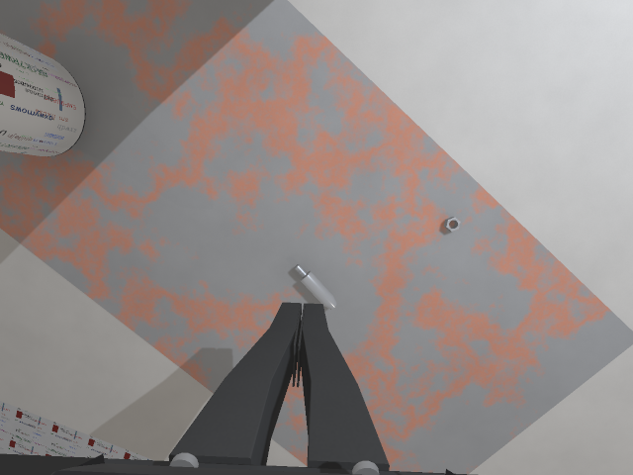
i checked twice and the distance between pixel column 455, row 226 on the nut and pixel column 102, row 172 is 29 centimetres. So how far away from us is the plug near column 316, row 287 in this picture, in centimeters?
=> The plug near column 316, row 287 sits 20 centimetres from the camera.
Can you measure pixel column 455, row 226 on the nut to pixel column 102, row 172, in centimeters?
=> The segment joining pixel column 455, row 226 on the nut and pixel column 102, row 172 has a length of 29 centimetres.
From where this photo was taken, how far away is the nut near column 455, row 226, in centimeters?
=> The nut near column 455, row 226 has a depth from the camera of 20 centimetres.
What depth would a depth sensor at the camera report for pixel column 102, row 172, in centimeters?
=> The camera is separated from pixel column 102, row 172 by 21 centimetres.
